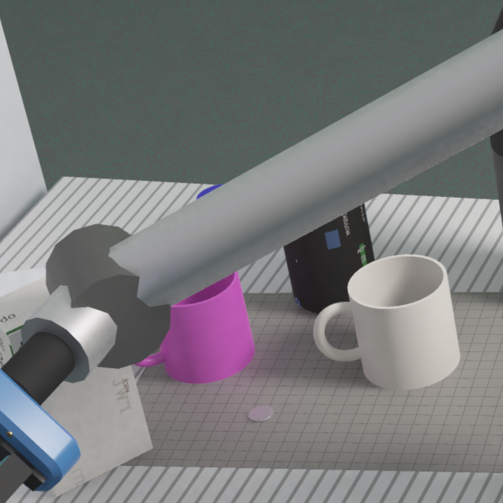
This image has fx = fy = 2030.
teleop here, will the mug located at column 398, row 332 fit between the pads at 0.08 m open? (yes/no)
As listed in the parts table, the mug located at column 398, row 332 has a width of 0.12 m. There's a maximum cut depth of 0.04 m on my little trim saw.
No
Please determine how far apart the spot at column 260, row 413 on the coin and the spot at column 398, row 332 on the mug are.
Around 0.14 m
